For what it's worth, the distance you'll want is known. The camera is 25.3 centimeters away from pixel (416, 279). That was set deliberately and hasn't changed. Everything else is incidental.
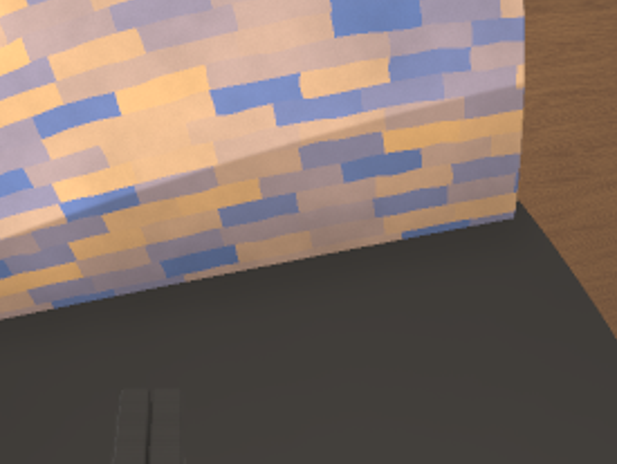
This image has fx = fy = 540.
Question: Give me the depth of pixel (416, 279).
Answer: According to the information above, 25.3 centimeters.

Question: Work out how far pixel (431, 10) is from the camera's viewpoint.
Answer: Depth: 21 centimeters.

